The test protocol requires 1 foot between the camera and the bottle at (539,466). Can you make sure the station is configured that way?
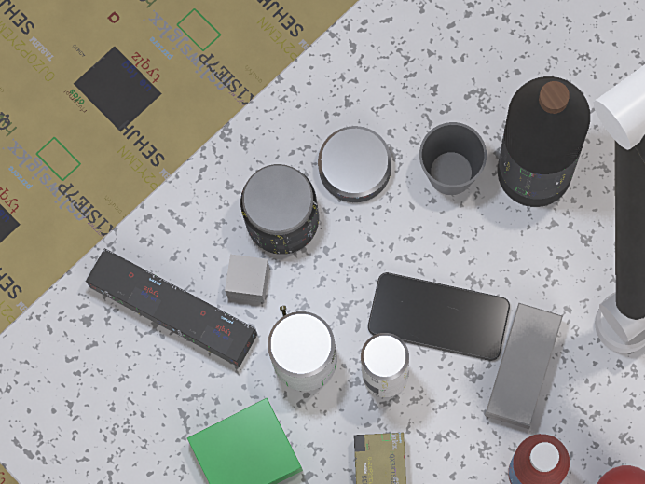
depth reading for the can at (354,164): 8 feet
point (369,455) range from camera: 7.8 feet
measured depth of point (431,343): 7.9 feet
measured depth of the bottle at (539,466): 7.3 feet
